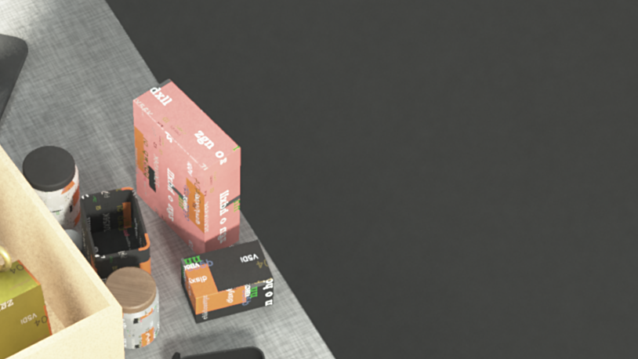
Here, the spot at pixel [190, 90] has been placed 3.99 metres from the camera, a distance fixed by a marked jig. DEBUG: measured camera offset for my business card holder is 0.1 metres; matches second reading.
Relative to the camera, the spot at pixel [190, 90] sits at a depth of 3.99 metres.
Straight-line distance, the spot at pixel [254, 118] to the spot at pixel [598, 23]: 0.59 metres.
